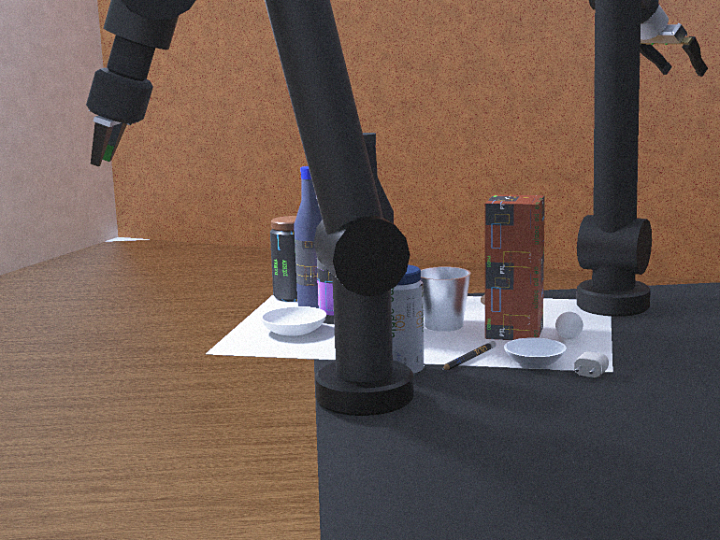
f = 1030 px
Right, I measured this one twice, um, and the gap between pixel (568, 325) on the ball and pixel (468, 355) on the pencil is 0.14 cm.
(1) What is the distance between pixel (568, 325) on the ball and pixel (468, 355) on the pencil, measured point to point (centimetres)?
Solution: I think there's been a mix-up: it looks like 16.7 cm, not 0.14 cm.
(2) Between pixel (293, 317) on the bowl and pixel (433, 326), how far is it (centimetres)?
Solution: 22.3 cm
